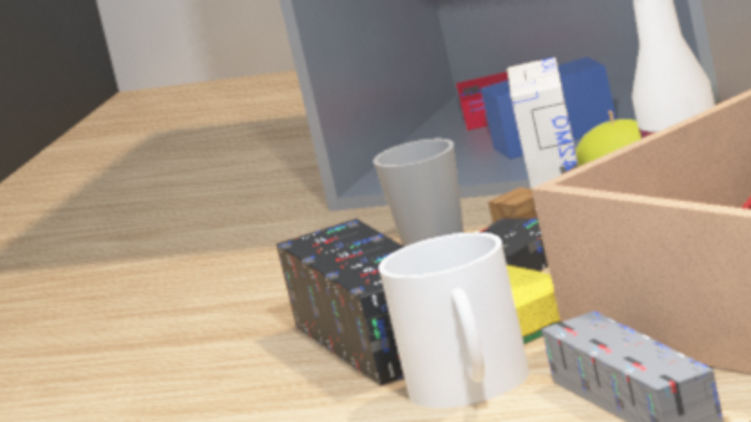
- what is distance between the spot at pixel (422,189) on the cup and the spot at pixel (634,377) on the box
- Close to 0.47m.
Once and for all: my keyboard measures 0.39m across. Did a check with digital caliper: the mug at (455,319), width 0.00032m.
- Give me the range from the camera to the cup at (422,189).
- Roughly 3.19m.
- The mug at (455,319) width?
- Roughly 0.09m. The 0.00032m figure must have the wrong number or unit.
